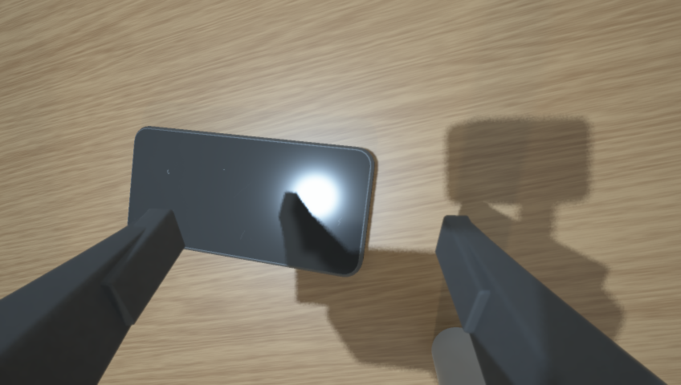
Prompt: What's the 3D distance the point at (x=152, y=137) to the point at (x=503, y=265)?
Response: 18.4 centimeters.

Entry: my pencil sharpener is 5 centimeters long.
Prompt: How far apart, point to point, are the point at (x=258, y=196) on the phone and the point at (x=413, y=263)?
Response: 9 centimeters.

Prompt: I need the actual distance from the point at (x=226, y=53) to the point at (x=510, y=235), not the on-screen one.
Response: 18.1 centimeters.

